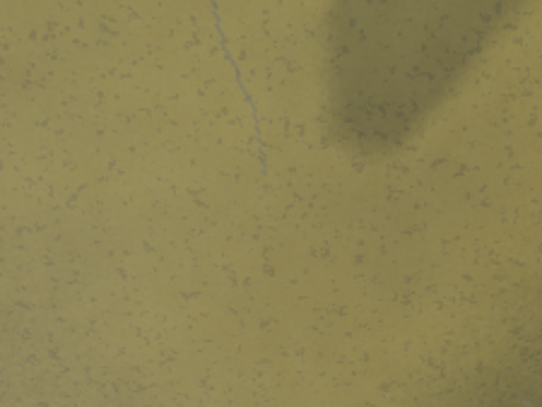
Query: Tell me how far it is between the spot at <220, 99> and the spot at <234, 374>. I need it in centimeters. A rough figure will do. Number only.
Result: 5
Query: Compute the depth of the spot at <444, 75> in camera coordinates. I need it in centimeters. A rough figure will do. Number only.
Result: 12
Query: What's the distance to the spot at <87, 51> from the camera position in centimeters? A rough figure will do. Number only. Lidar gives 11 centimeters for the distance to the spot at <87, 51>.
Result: 11
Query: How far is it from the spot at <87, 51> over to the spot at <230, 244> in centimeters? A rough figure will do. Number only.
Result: 3
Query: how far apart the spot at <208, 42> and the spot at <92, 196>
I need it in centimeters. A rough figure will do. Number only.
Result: 3
